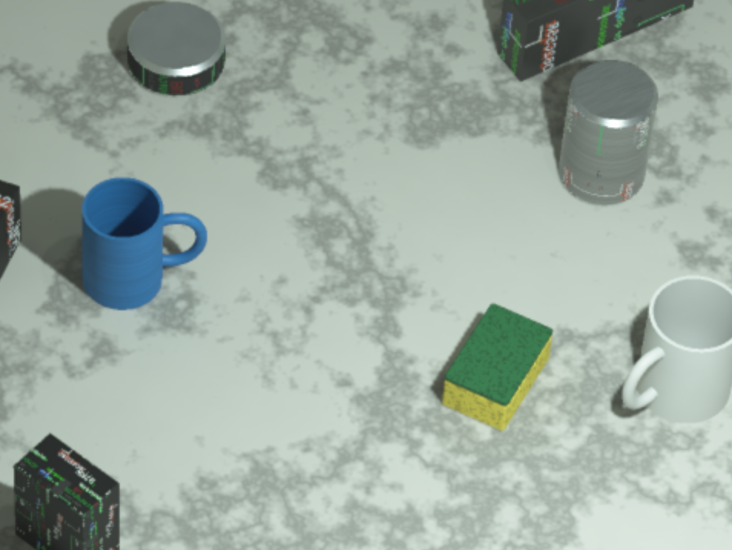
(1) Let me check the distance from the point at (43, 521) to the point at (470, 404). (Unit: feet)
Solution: Around 1.2 ft, point to point.
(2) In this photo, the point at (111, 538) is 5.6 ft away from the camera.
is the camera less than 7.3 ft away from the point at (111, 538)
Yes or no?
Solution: yes
